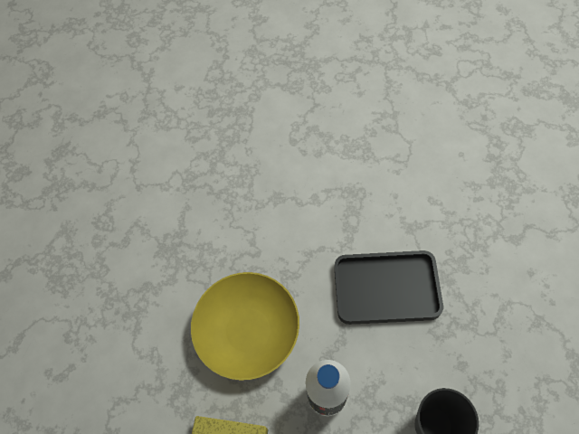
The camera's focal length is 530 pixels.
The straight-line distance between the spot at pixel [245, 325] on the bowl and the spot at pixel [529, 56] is 85 centimeters.
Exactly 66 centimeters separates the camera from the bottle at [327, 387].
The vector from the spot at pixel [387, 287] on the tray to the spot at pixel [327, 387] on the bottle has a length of 28 centimeters.
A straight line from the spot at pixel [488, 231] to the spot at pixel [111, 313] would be 67 centimeters long.
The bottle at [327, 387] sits 66 centimeters from the camera.
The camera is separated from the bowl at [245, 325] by 88 centimeters.
